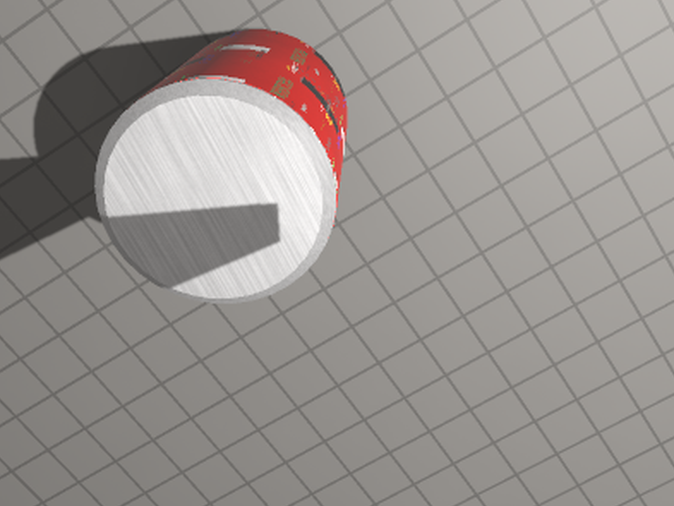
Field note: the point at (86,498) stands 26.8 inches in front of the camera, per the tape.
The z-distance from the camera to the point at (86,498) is 26.8 inches.
